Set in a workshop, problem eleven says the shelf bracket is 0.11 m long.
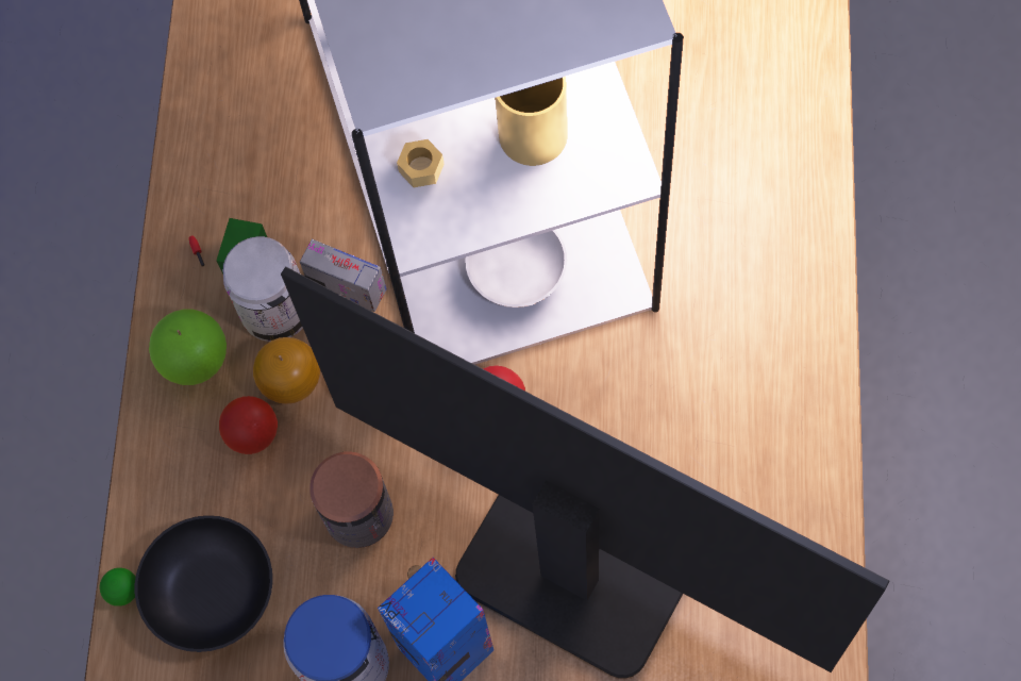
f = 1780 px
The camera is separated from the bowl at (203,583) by 1.87 m.
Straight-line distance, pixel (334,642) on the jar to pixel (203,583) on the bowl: 0.23 m.
